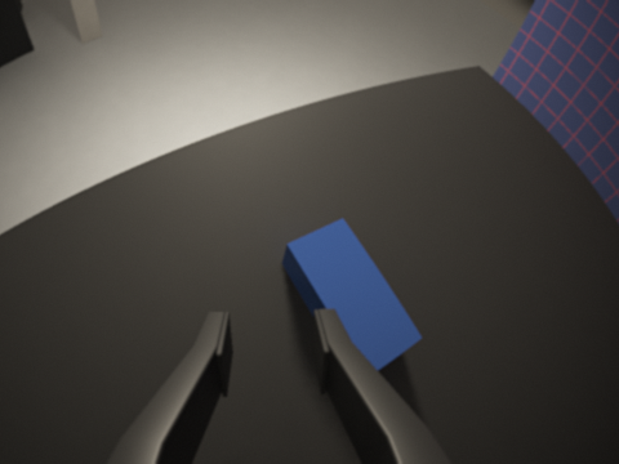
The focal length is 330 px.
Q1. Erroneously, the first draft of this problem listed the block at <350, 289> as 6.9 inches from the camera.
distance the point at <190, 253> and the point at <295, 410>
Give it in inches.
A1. 4.1 inches or so.

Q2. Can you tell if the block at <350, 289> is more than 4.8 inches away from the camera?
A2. Yep

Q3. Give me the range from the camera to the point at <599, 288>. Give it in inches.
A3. Close to 9.1 inches.

